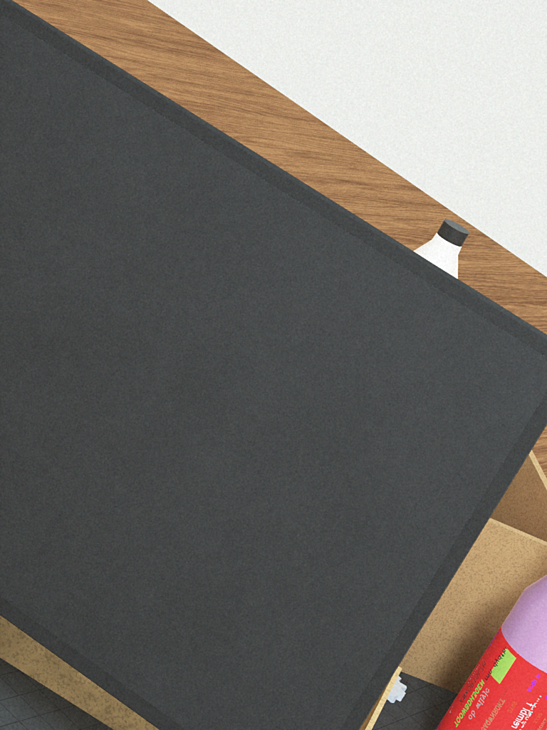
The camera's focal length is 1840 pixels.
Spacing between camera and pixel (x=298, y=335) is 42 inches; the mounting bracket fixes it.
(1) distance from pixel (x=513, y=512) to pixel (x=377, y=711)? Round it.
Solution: approximately 18 inches
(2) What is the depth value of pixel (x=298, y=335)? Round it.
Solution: 42 inches
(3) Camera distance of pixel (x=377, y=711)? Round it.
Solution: approximately 57 inches
